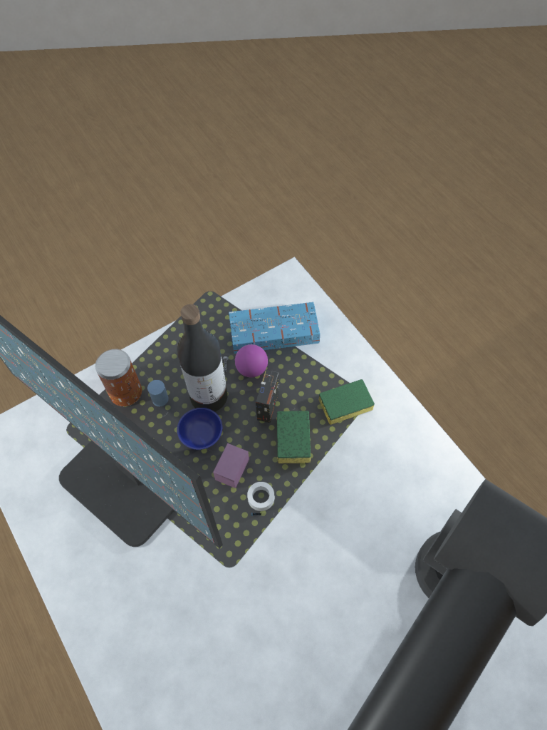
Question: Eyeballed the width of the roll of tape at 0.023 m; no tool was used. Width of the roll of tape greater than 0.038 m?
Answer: Yes.

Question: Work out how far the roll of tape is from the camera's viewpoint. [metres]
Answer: The camera sees the roll of tape at a depth of 1.222 m.

